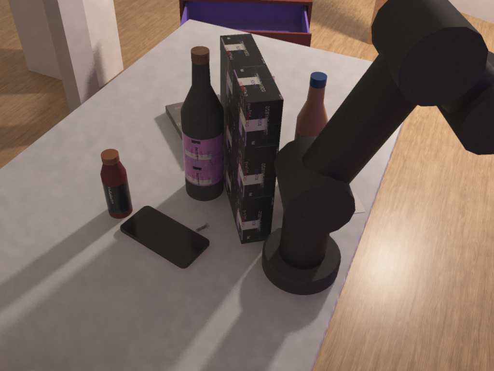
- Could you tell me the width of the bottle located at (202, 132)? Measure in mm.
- Just about 73 millimetres.
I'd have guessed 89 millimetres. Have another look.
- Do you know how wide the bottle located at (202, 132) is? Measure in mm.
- 73 millimetres
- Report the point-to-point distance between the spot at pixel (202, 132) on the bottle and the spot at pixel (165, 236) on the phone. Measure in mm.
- Roughly 198 millimetres.
